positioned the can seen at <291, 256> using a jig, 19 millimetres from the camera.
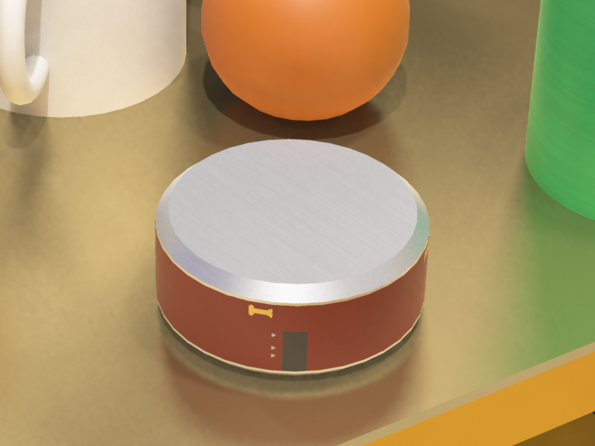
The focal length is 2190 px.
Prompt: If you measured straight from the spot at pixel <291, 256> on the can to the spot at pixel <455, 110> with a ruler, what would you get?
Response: 154 millimetres

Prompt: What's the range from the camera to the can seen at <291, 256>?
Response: It looks closer to 656 millimetres, so I'd double-check that 19 millimetres.

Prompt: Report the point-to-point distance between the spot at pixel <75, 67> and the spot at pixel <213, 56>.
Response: 49 millimetres

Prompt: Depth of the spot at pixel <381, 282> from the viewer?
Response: 653 millimetres

